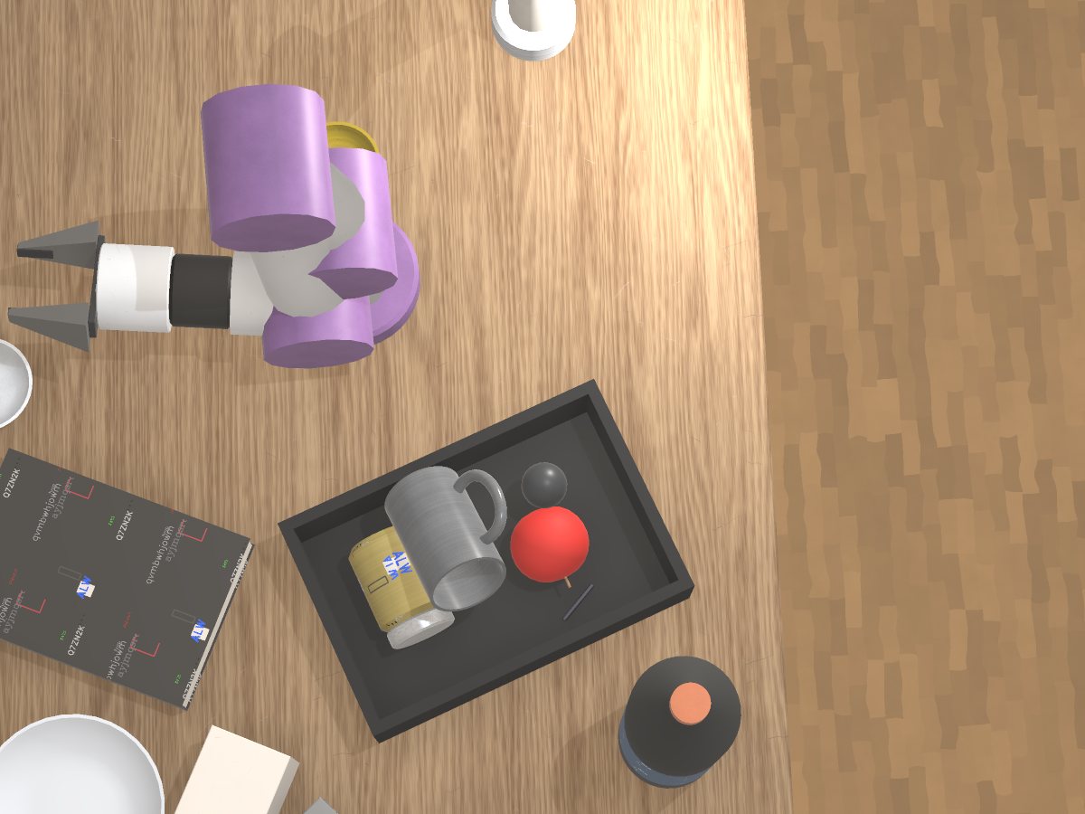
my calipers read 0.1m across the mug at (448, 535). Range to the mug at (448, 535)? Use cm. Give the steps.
Physical size ≈ 10.0 cm (as stated)
Edge pixels: (408, 556), (505, 508)
Apparent size = √((505 - 408)² + (556 - 508)²) = 108 px
Focal length ≈ 2350 px
Distance = focal length × physical size / apparent size = 2350 × 10.0 / 108 = 217.6 cm
